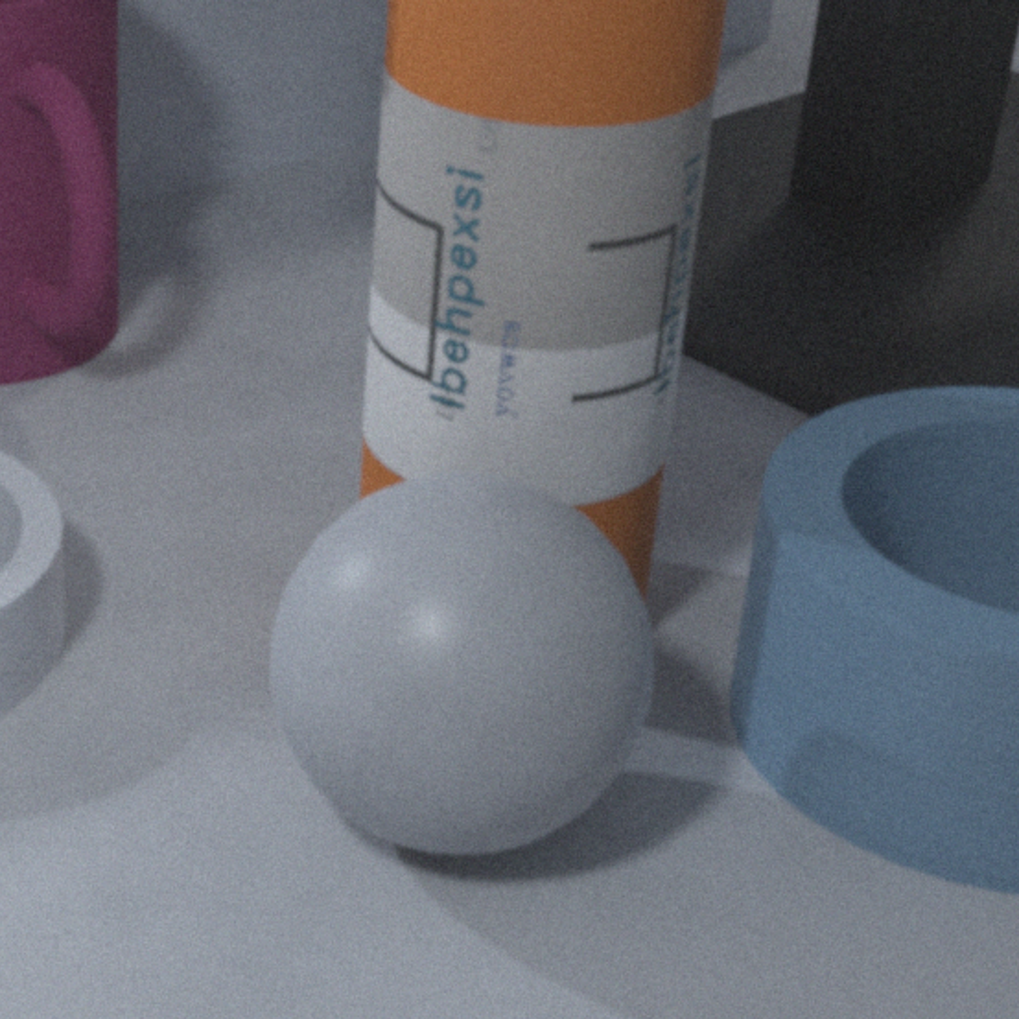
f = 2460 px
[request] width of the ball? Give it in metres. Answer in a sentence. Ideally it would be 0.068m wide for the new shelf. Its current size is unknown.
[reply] The ball measures 0.064 m across.
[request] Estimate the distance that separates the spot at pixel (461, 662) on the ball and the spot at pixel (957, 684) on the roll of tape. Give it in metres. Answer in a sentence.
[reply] A straight line from the spot at pixel (461, 662) on the ball to the spot at pixel (957, 684) on the roll of tape would be 0.088 m long.
